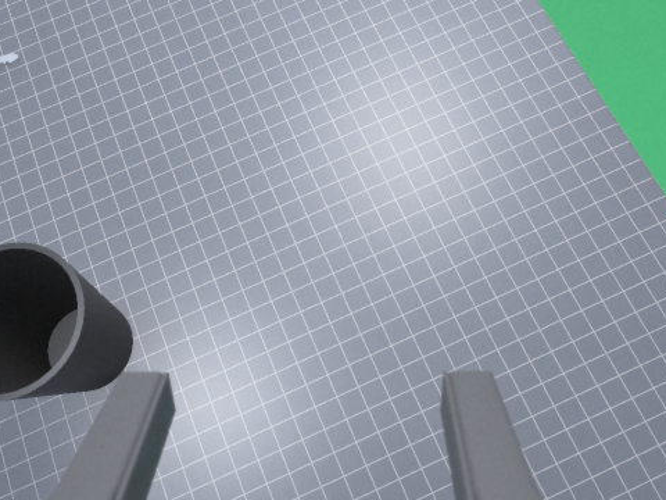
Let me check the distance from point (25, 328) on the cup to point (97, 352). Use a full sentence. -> Measured point to point, point (25, 328) on the cup and point (97, 352) are 6.5 centimetres apart.
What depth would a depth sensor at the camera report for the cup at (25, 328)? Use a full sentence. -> The range from the camera to the cup at (25, 328) is 35.3 centimetres.
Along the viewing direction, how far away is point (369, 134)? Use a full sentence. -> Seen from the camera, point (369, 134) lies at a depth of 39.6 centimetres.
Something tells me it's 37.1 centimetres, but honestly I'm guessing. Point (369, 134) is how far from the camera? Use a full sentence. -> The scene depth at point (369, 134) is 39.6 centimetres.
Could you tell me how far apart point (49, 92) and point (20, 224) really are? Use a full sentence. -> Taking depth into account, point (49, 92) and point (20, 224) are 9.3 centimetres apart.
